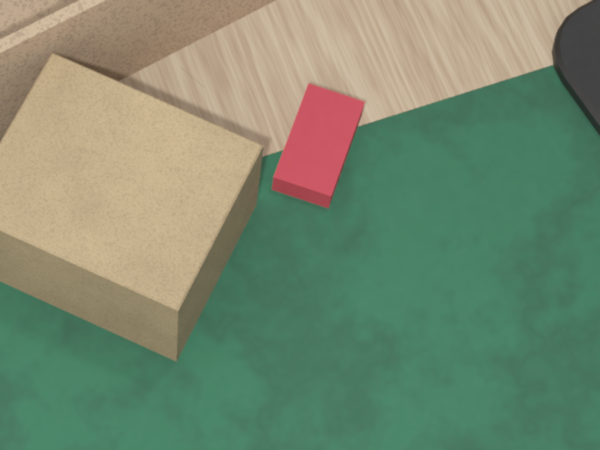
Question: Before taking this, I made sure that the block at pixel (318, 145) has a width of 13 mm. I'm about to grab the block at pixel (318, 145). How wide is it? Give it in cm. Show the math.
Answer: True size ≈ 1.3 cm, as given
Answer: 1.3 cm
